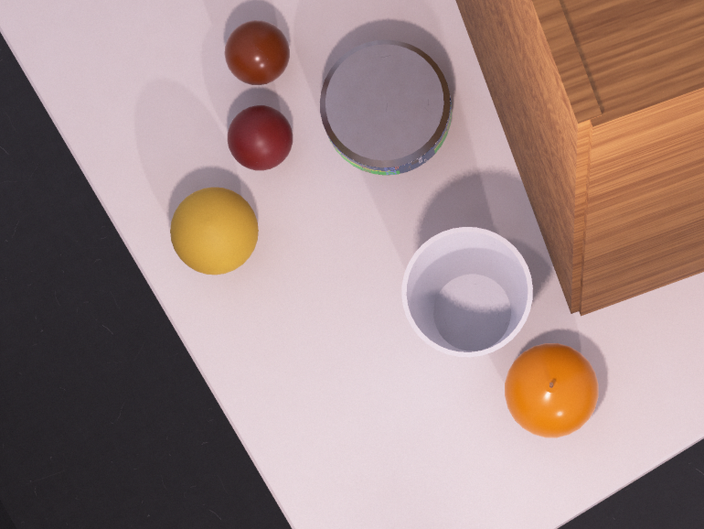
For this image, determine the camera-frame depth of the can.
5.6 ft
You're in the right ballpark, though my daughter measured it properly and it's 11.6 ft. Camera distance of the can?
11.6 ft
